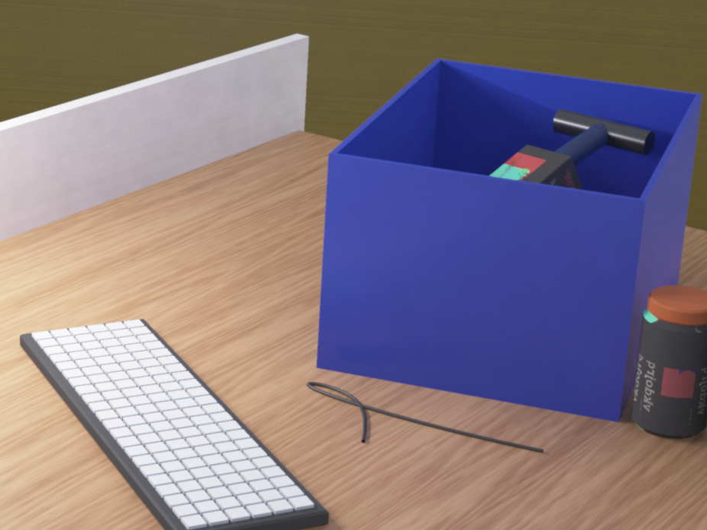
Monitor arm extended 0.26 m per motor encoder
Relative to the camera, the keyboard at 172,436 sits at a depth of 1.66 m.
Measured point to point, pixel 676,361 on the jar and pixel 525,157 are 0.31 m apart.
